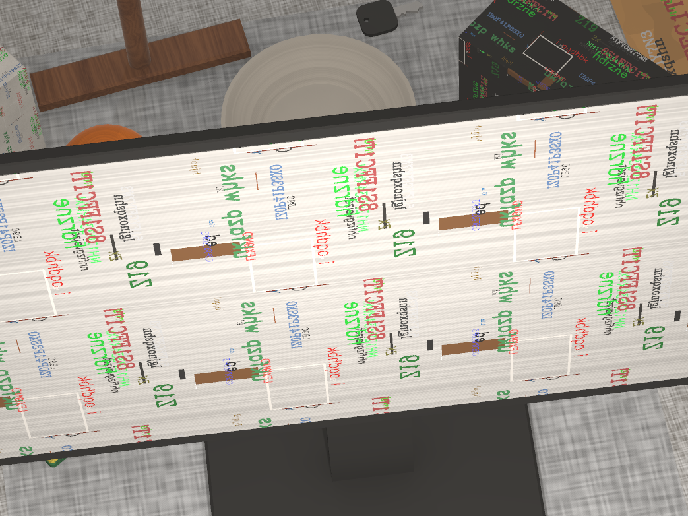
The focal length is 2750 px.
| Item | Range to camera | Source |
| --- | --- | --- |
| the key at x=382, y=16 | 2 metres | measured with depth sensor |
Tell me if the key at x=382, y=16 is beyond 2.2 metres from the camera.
No

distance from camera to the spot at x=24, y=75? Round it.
That's 1.8 metres.

